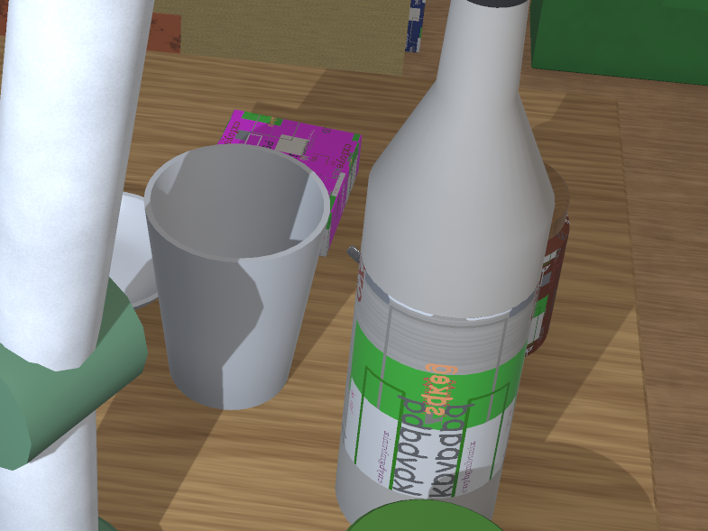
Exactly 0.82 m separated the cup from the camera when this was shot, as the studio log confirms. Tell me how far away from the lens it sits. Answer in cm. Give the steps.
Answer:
Depth ~ 82.0 cm (from the question)
No estimate is needed, so the answer is 82.0 cm.
